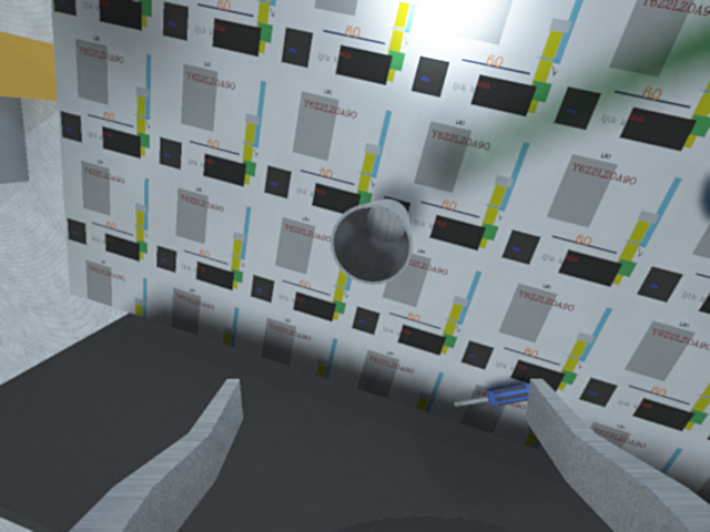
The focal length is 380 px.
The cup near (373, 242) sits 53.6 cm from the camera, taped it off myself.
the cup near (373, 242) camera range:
53.6 cm
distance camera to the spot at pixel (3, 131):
139.1 cm
